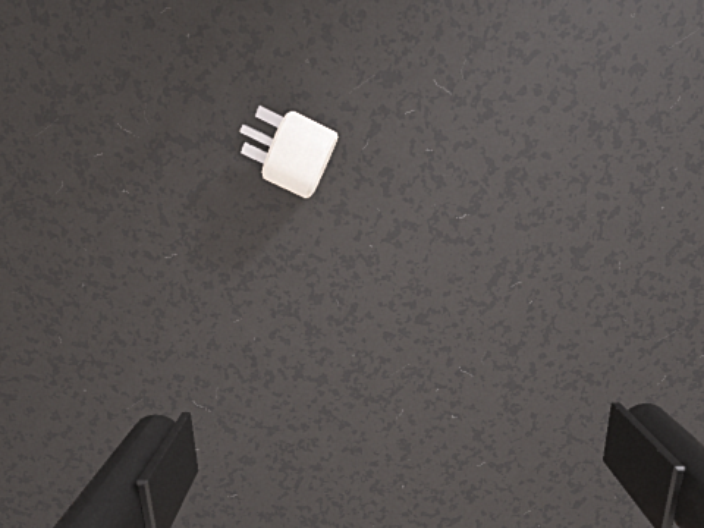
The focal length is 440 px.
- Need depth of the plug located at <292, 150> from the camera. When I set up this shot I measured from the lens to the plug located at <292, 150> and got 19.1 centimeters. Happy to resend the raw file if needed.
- The distance from the camera to the plug located at <292, 150> is 19.1 centimeters.
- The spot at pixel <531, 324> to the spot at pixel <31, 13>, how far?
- The straight-line distance between the spot at pixel <531, 324> and the spot at pixel <31, 13> is 29.7 centimeters.
